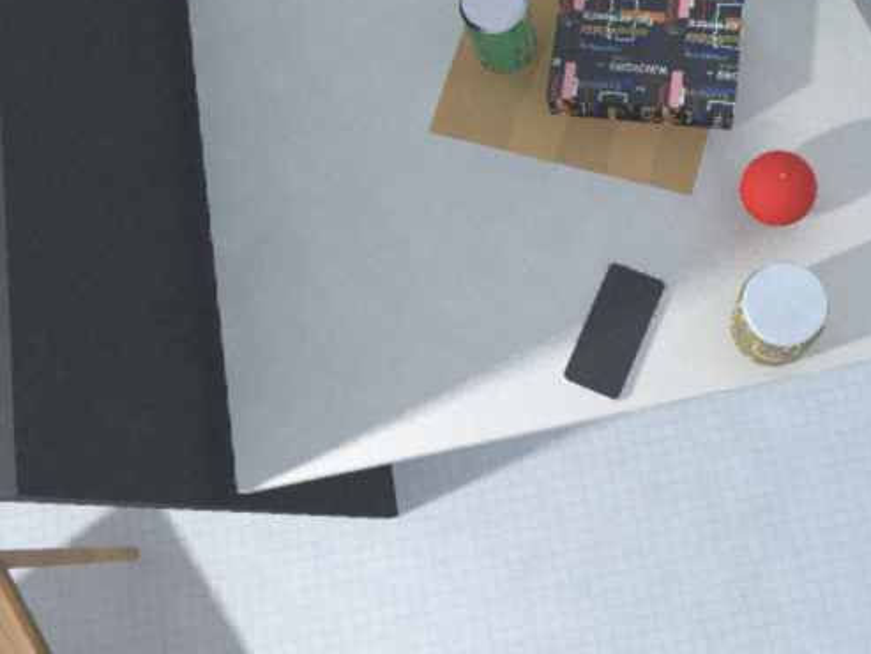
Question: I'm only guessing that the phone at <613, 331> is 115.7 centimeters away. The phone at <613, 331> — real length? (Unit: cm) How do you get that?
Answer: Distance: about 109.8 cm
Edges: (589, 392), (639, 271)
Span in pixels = sqrt((639 - 589)^2 + (392 - 271)^2) = 131 px
Focal length: about 1040 px
Real span = distance * span in pixels / focal length = 109.8 * 131 / 1040 = 13.8 cm
